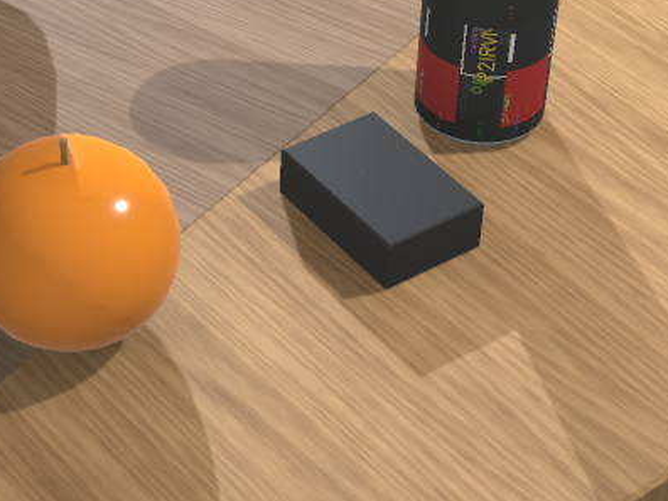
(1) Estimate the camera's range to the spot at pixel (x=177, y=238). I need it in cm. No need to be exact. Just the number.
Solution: 69
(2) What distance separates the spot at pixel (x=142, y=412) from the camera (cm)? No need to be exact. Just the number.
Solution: 69
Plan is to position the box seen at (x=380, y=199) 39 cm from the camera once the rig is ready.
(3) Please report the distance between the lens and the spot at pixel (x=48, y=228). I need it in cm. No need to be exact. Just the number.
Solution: 66
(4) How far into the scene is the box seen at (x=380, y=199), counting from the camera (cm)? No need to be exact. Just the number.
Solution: 75
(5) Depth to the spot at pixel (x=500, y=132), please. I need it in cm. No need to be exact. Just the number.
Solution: 80
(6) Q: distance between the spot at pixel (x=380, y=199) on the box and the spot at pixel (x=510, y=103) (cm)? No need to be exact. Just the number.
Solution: 8
